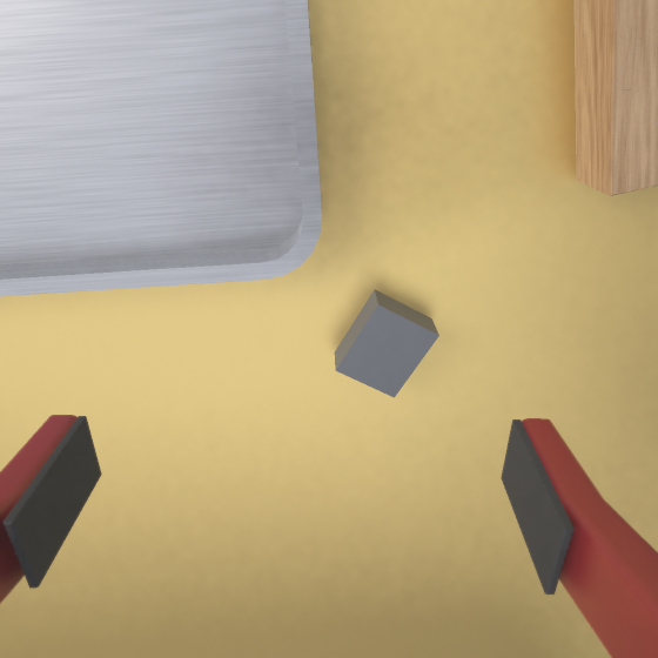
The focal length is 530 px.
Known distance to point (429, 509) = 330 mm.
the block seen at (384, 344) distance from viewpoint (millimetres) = 255
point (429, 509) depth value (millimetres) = 330
